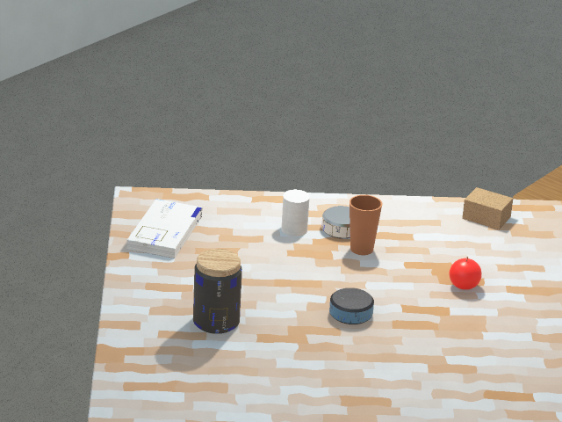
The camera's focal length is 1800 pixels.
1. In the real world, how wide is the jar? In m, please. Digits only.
0.09
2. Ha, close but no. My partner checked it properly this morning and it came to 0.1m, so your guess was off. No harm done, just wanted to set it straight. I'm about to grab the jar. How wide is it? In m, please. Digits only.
0.1
